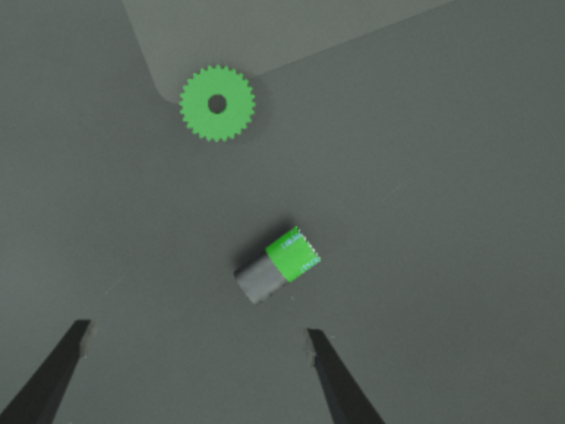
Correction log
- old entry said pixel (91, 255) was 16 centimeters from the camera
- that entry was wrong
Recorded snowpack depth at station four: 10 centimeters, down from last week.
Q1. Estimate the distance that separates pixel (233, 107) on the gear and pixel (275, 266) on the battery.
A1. 10.1 centimeters

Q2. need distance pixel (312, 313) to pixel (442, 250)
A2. 9.6 centimeters

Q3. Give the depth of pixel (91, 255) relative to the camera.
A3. 33.5 centimeters

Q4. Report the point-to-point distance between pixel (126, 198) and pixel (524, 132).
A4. 25.6 centimeters

